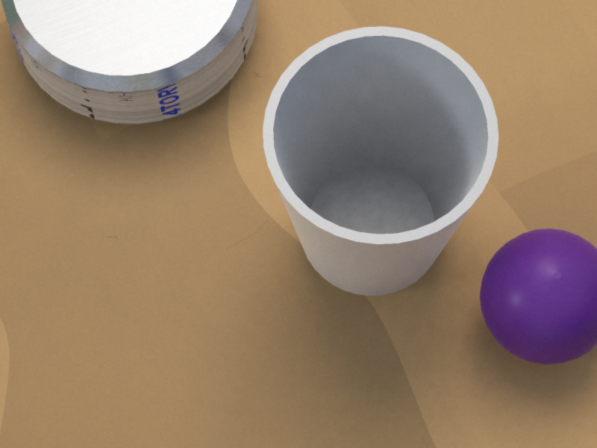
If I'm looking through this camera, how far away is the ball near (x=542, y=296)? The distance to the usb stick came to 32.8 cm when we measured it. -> 51.9 cm.
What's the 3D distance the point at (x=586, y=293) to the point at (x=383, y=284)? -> 6.5 cm.
